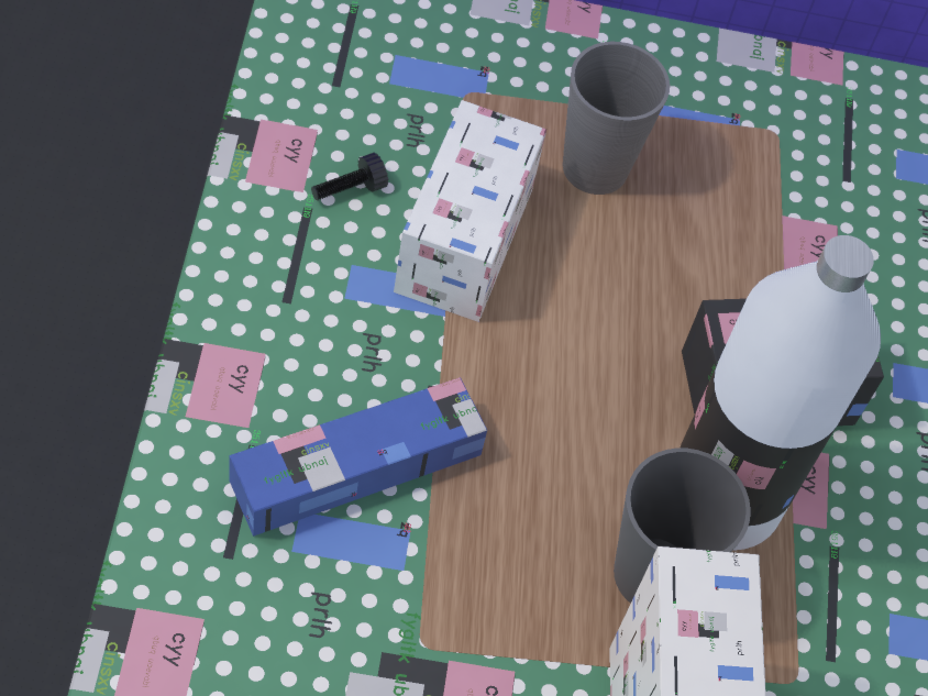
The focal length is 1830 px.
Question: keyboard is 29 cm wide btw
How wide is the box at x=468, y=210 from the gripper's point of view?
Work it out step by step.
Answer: Depth: about 135.1 cm
Opposite edges: (421, 191), (516, 229)
Size in pixels = sqrt((516 - 421)^2 + (229 - 191)^2) = 102 px
True size = depth * size in pixels / focal length = 135.1 * 102 / 1830 = 7.5 cm
